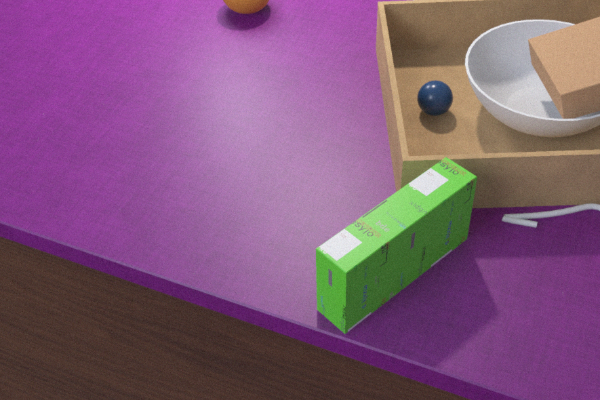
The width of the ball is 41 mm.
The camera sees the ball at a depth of 1000 mm.
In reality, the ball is 41 mm wide.
